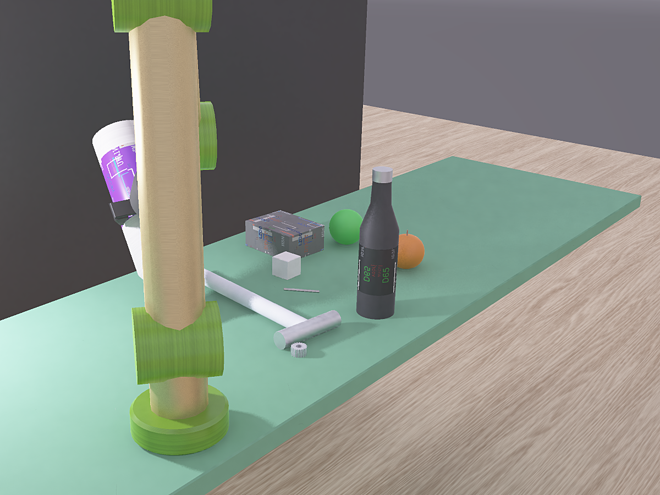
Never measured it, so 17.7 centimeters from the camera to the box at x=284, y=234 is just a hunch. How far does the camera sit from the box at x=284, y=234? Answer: 150.7 centimeters
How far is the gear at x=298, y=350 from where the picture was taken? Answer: 118.3 centimeters
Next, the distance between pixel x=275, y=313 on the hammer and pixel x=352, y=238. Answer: 35 centimeters
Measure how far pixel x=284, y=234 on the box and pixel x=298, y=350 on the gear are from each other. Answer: 36.5 centimeters
